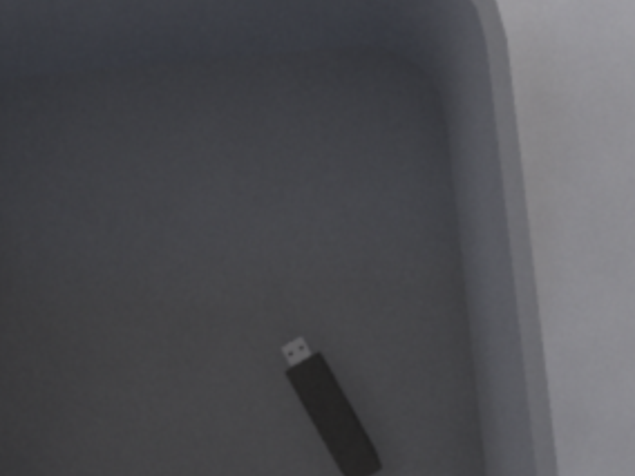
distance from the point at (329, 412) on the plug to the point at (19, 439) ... 4 inches
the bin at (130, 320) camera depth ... 11 inches
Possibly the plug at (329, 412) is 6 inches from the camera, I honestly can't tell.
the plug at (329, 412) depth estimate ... 10 inches
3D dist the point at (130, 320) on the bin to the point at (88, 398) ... 1 inch
